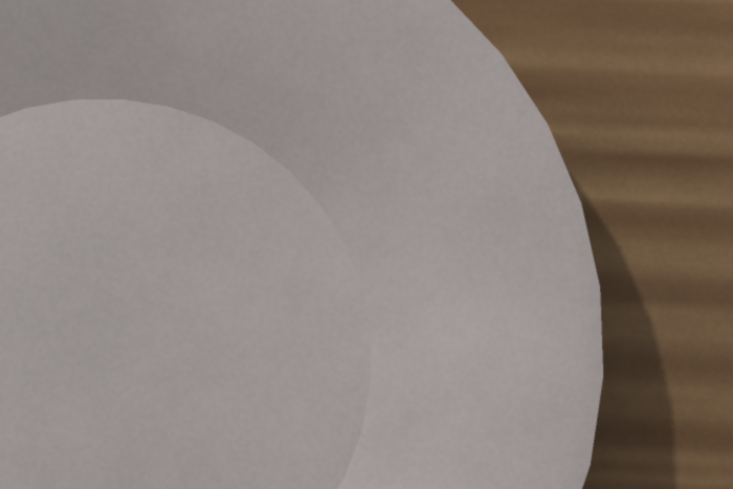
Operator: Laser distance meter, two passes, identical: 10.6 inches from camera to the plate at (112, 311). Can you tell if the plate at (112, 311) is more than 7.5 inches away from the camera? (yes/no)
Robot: Yes
